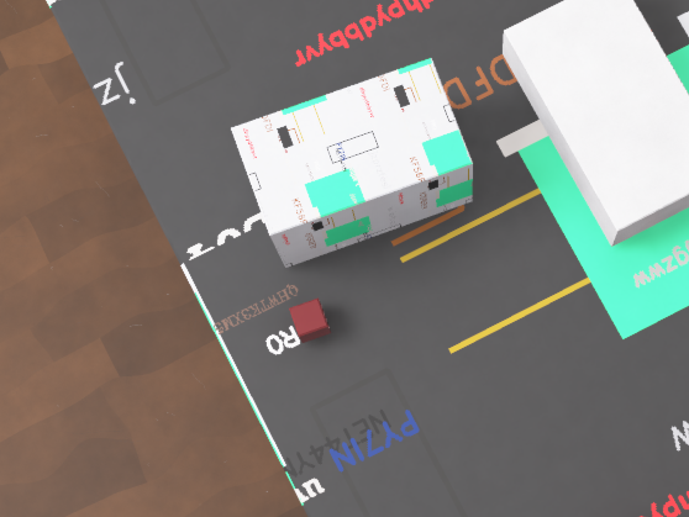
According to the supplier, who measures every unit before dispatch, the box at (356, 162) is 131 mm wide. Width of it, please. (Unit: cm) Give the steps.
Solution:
True span ~ 13.1 cm (your figure)
So the width is 13.1 cm.
